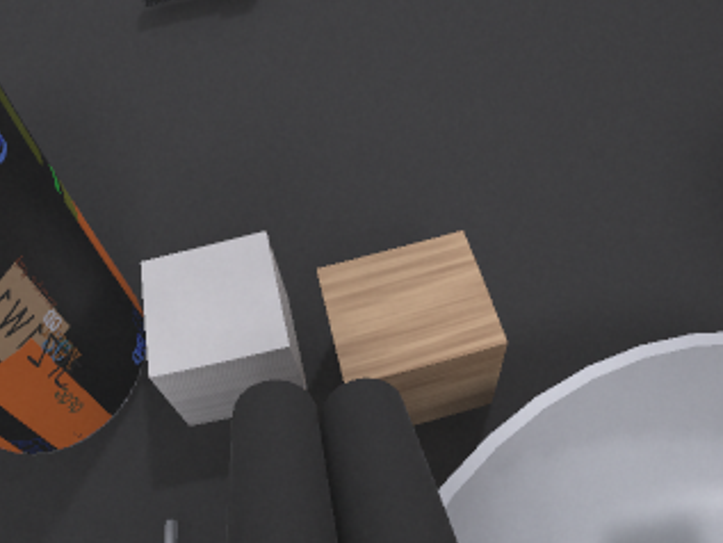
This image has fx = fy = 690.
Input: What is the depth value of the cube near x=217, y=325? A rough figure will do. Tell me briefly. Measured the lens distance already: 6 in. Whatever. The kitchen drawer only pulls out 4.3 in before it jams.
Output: Using the given value, 6 in.
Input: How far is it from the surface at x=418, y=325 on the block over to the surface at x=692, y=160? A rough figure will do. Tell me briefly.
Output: 5 in
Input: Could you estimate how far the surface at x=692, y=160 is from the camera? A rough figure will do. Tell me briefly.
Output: 8 in.
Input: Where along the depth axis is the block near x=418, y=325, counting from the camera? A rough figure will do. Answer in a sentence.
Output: It's 6 in away.
